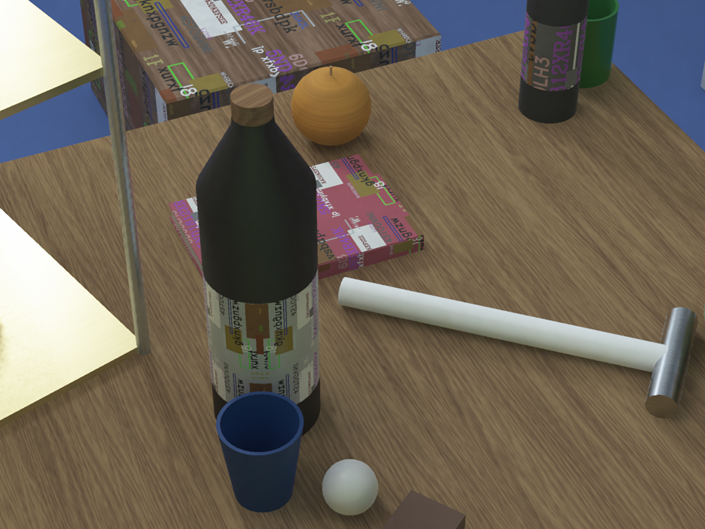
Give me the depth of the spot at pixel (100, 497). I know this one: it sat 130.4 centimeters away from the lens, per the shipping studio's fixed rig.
It's 130.4 centimeters away.
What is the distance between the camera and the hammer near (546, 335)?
The camera is 142 centimeters from the hammer near (546, 335).
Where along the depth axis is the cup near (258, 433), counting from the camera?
130.4 centimeters from the camera.
